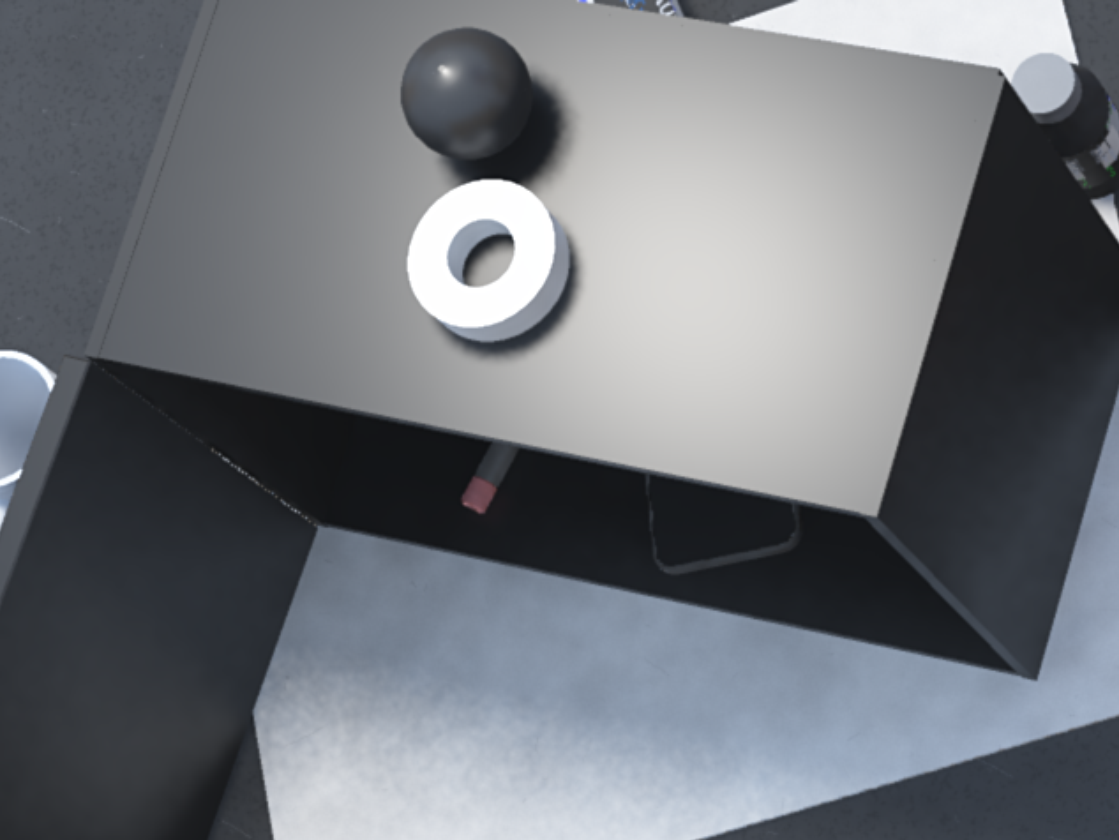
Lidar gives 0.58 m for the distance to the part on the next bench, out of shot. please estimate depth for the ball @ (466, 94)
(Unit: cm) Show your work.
Actual size ≈ 5.6 cm
Endpoints: (401, 94), (532, 94)
Size in the image = 532 - 401 = 131 px
Focal length ≈ 4480 px
Distance from the camera = focal length × actual size / size in the image = 4480 × 5.6 / 131 = 191.5 cm
